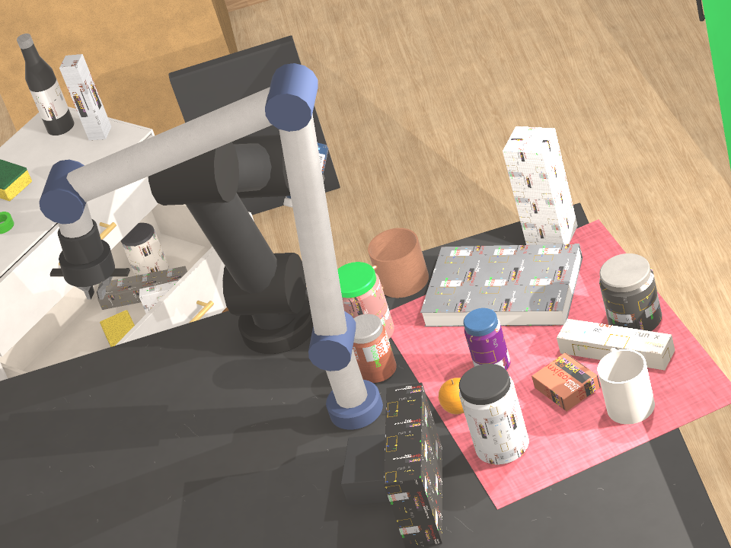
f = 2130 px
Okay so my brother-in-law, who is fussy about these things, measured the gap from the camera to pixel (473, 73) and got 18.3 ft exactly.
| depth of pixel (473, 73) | 18.3 ft |
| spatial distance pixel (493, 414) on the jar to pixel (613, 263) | 1.2 ft |
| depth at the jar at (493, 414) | 10.8 ft |
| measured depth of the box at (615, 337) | 11.4 ft |
